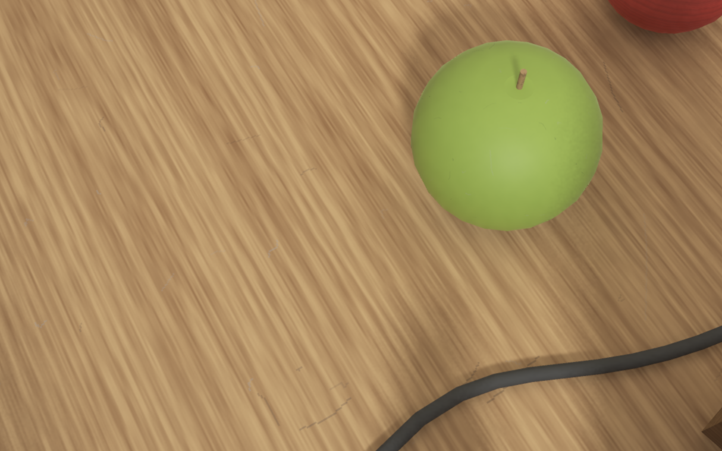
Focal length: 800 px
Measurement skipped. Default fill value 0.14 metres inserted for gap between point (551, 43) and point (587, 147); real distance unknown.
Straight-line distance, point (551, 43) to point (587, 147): 0.11 metres.
